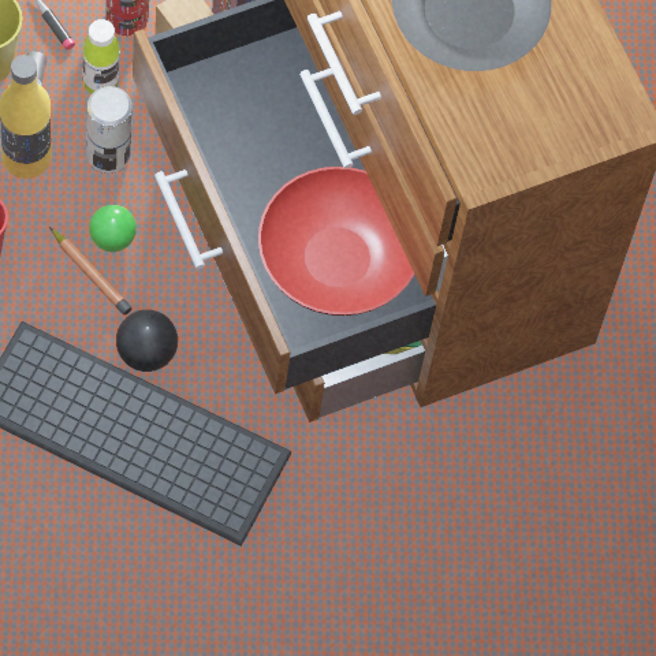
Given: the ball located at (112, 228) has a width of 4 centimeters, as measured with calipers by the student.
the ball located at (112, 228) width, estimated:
4 centimeters
